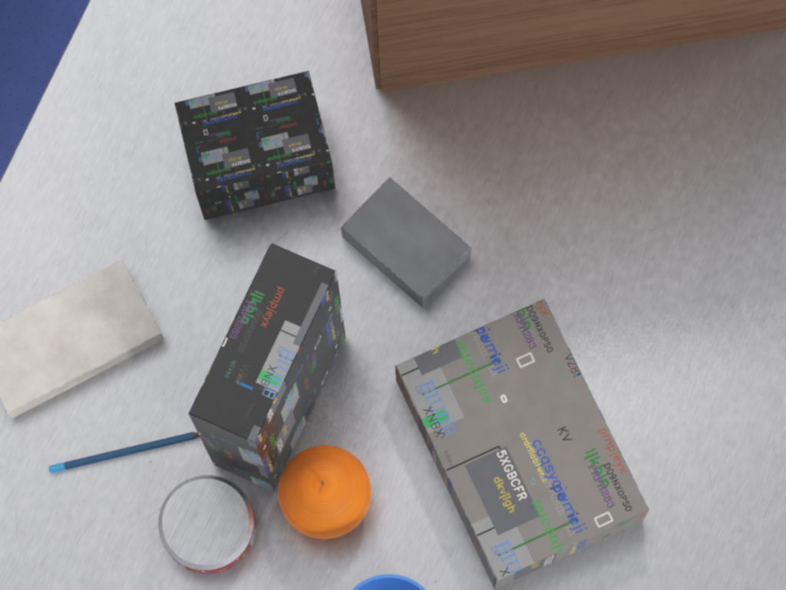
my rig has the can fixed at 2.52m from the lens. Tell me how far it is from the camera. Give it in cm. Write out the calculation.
Depth ≈ 252.0 cm (as stated)
No estimate is needed, so the answer is 252.0 cm.
